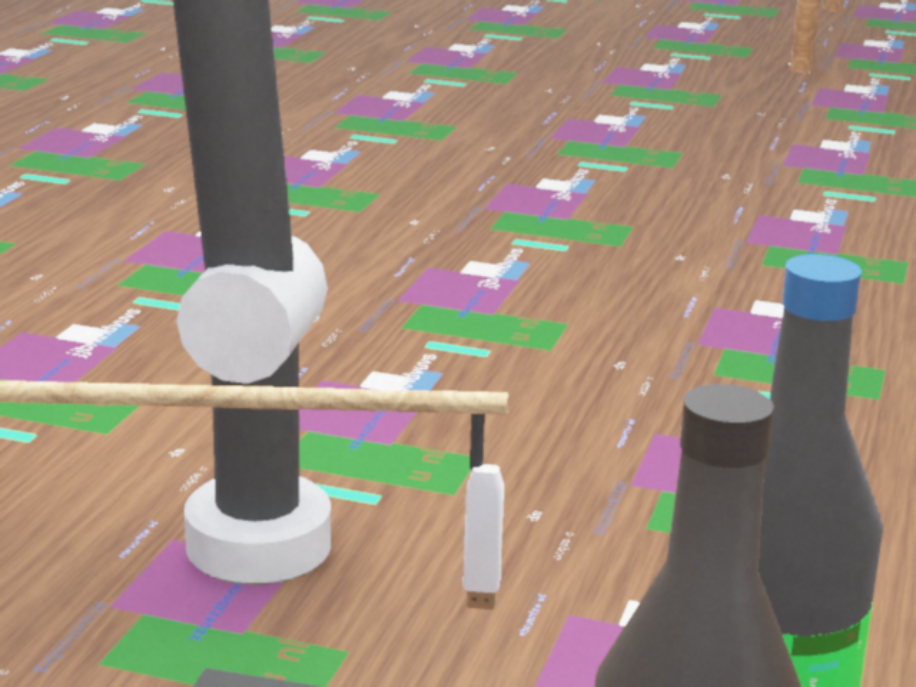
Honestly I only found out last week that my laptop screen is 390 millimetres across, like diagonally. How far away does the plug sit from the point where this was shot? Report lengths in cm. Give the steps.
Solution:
True size ≈ 1.0 cm
Edges: (466, 536), (502, 537)
Size in the image = √((502 − 466)² + (537 − 536)²) = 36 px
Focal length ≈ 1740 px
Depth = focal length × true size / size in the image = 1740 × 1.0 / 36 = 48.3 cm
